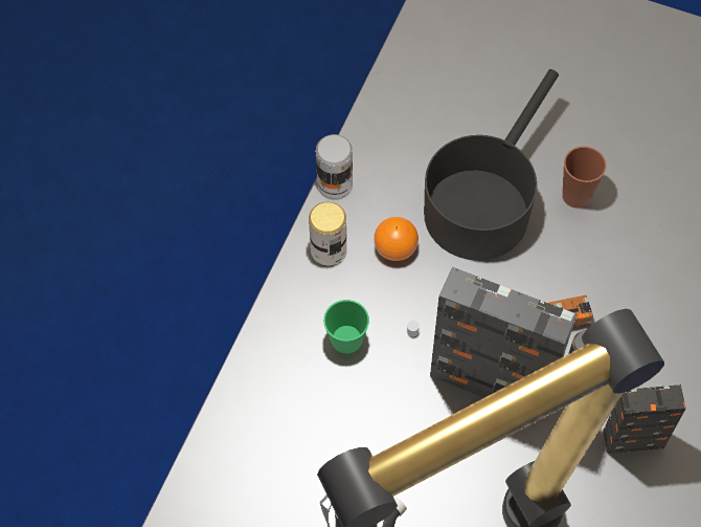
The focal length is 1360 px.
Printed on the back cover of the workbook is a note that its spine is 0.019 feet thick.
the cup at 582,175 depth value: 8.2 feet
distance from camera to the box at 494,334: 6.9 feet
